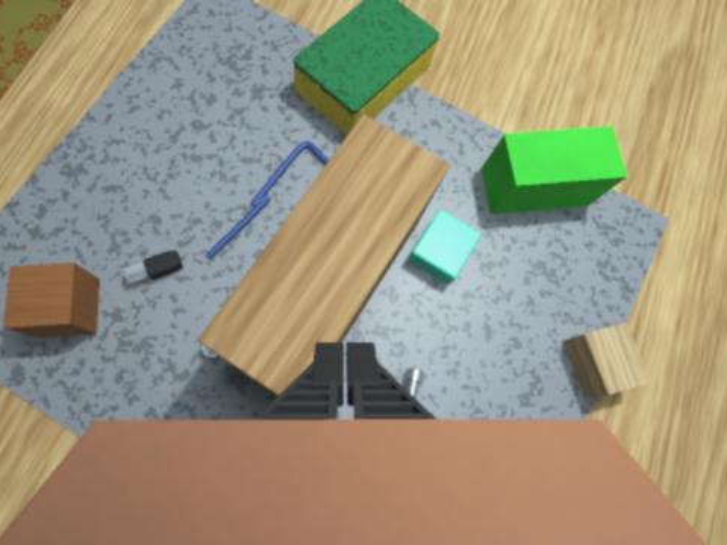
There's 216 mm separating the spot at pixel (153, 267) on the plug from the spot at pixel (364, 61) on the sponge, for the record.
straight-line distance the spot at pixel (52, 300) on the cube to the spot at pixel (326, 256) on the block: 178 mm.
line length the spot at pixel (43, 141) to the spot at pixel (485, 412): 387 mm.
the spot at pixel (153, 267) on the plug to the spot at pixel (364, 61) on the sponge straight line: 216 mm.
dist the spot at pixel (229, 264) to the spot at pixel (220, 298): 27 mm.
